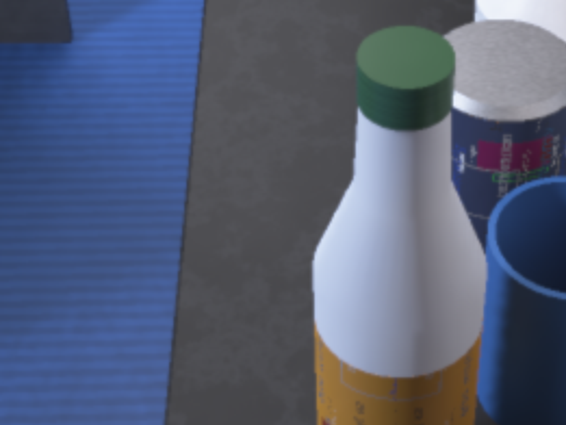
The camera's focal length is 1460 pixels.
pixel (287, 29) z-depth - 820 millimeters
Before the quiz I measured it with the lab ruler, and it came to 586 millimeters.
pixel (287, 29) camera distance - 586 millimeters
